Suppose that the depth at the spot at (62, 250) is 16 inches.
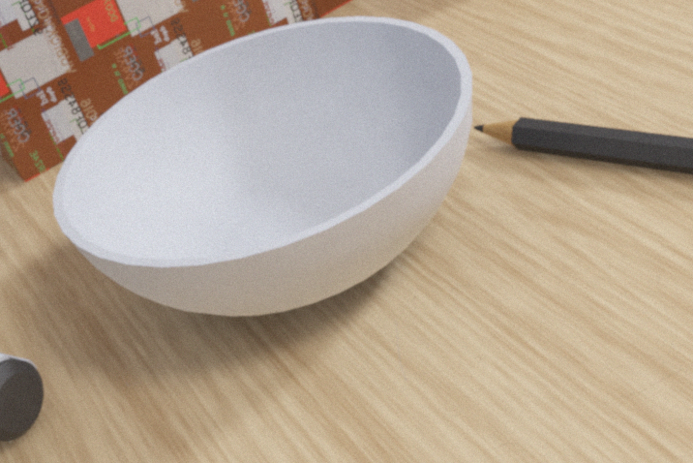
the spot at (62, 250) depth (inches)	16
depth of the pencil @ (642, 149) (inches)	14
